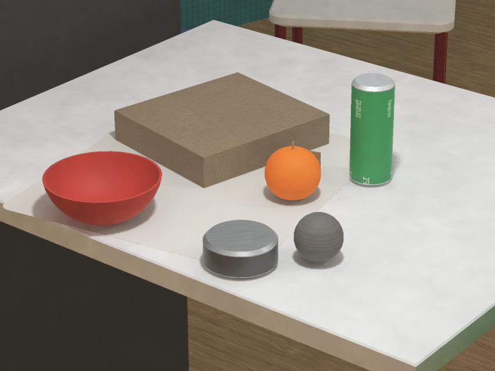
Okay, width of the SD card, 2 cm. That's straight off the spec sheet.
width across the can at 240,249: 8 cm.
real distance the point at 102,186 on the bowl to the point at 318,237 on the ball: 32 cm.
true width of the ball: 6 cm.
